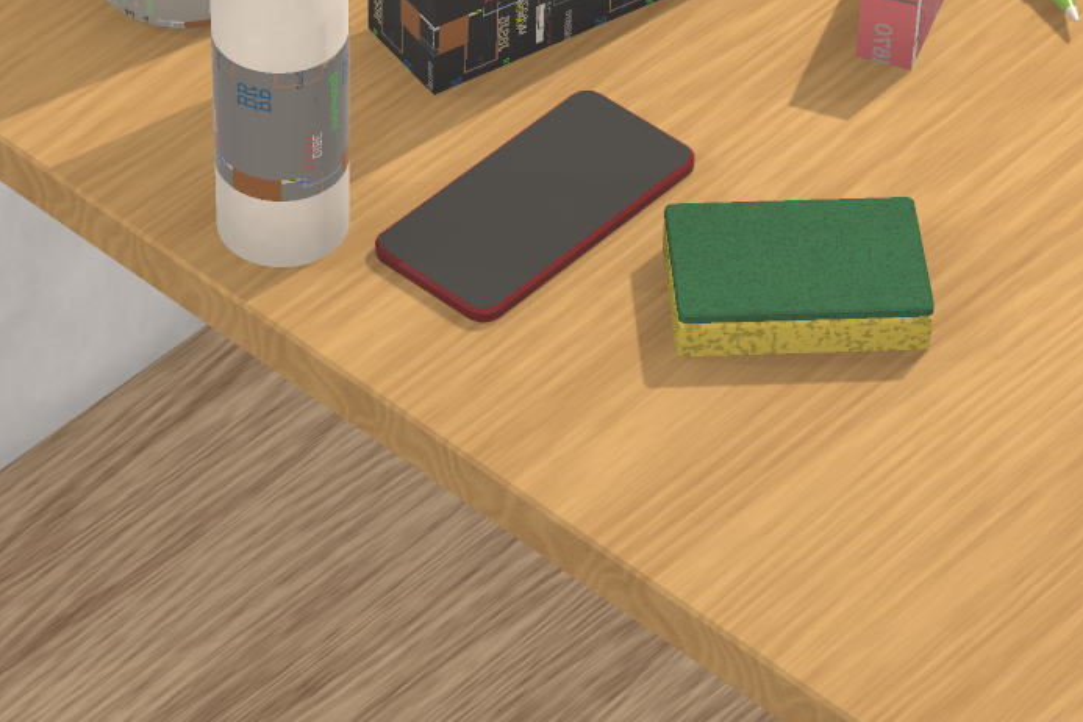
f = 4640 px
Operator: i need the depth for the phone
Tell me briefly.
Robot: Relative to the camera, the phone sits at a depth of 2.09 m.
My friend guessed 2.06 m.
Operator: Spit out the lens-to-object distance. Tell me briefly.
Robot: The camera sees the phone at a depth of 2.09 m.
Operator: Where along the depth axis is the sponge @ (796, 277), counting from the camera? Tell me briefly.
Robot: The sponge @ (796, 277) is at a depth of 2.03 m.
